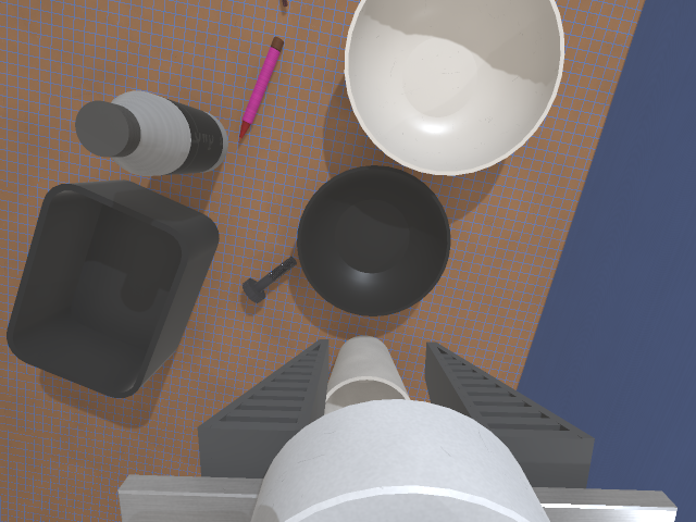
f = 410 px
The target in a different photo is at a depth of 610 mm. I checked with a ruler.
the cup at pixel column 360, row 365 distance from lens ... 327 mm.
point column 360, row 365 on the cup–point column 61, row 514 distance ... 418 mm.
